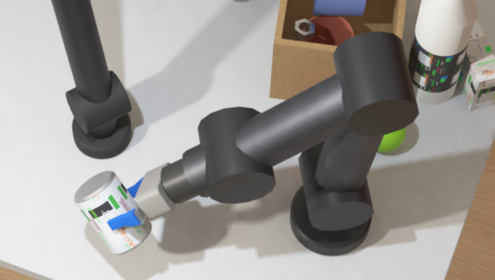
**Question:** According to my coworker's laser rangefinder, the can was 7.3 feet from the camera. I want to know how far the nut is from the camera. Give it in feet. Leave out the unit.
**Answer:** 8.1

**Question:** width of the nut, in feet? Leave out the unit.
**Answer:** 0.1

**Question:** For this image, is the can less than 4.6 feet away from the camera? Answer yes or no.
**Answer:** No

